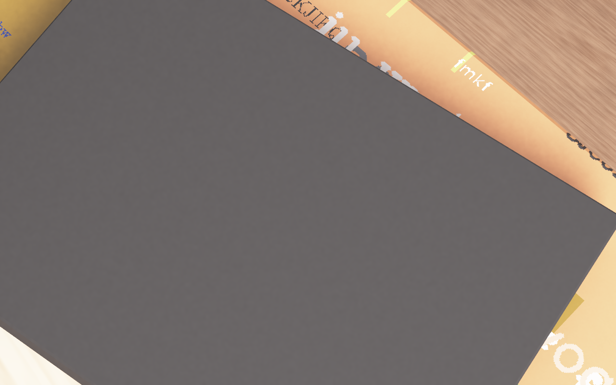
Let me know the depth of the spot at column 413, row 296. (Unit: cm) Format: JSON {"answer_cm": 38.6}
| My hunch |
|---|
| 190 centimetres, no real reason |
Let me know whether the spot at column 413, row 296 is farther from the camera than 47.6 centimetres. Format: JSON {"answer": false}
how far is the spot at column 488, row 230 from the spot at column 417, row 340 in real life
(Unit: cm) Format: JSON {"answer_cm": 4.3}
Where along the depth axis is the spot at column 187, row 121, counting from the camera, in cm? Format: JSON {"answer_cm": 40.8}
